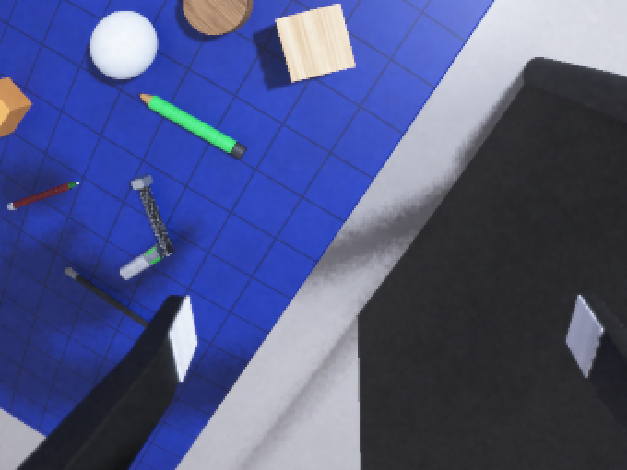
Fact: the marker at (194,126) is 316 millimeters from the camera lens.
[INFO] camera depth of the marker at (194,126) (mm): 316
